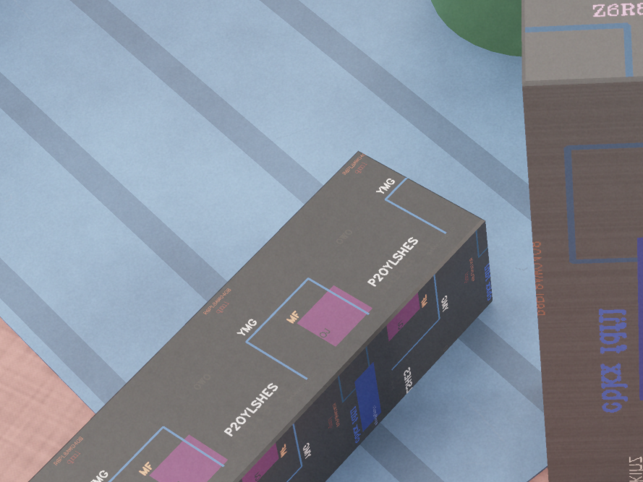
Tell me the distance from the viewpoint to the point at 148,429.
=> Approximately 66.3 cm.
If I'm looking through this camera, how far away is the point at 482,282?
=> It's roughly 71.3 cm from the lens.
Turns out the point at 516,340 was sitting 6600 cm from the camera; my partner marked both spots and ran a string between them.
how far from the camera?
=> That 6600 cm doesn't fit this picture. I'd estimate 71.6 cm.
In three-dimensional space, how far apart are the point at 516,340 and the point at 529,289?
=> I get 1.9 cm.
